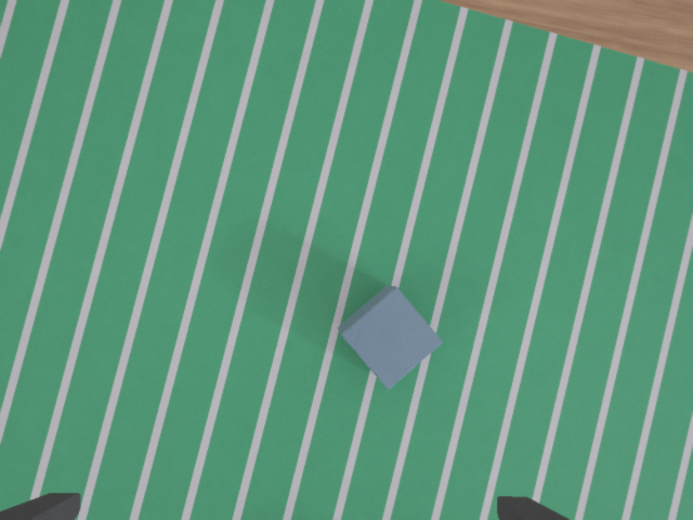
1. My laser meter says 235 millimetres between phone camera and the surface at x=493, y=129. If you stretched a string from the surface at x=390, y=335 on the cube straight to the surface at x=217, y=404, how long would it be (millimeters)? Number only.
76
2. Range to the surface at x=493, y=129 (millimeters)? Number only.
235
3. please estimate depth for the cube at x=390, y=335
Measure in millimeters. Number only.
204
